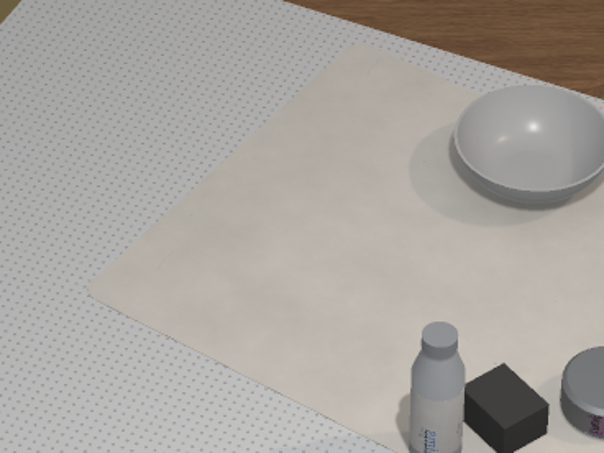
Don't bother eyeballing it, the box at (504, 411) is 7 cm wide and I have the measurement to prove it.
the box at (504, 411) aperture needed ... 7 cm.
